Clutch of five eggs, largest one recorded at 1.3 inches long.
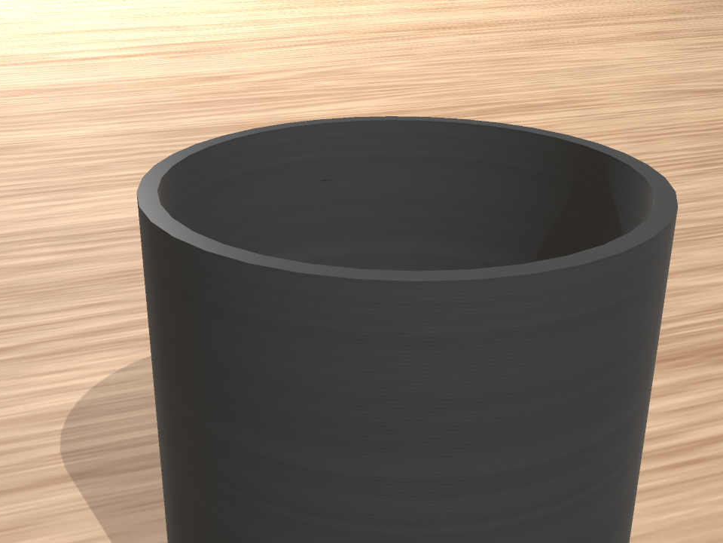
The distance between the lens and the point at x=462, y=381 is 4.4 inches.
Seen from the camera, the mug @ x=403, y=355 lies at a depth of 4.4 inches.
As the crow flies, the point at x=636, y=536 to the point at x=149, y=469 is 4 inches.
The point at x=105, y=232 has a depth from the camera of 13.5 inches.
